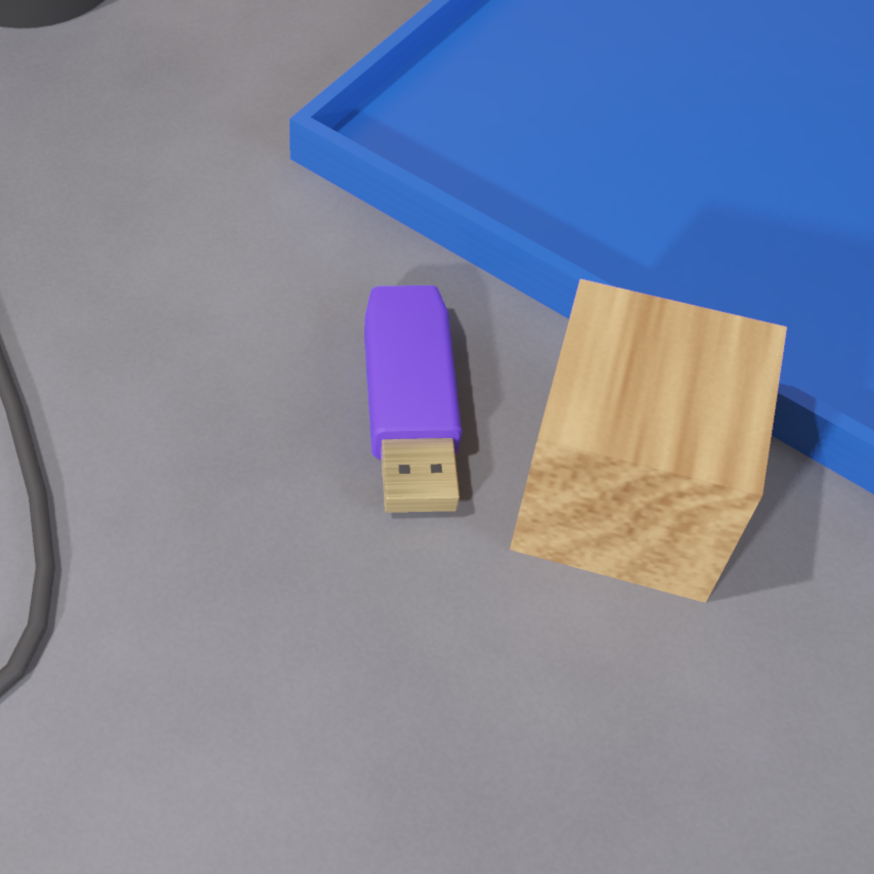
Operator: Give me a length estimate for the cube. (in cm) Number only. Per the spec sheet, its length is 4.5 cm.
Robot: 4.5
